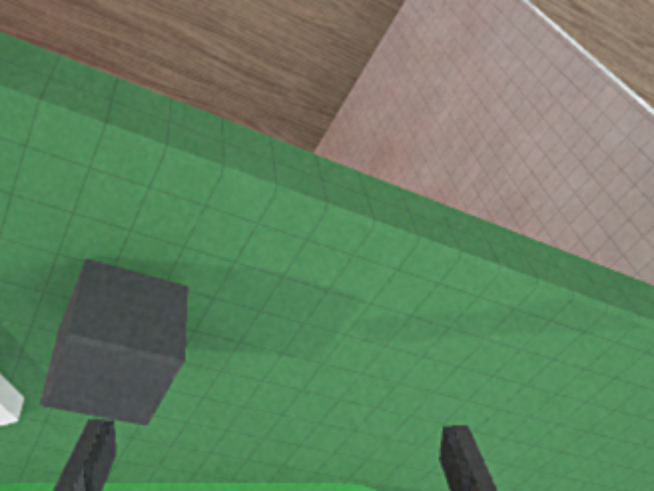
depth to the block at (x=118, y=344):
15.8cm
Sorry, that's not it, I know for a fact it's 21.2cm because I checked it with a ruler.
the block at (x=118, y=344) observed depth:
21.2cm
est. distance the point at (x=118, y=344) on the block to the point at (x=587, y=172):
73.6cm
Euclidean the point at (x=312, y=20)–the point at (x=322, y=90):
18.2cm
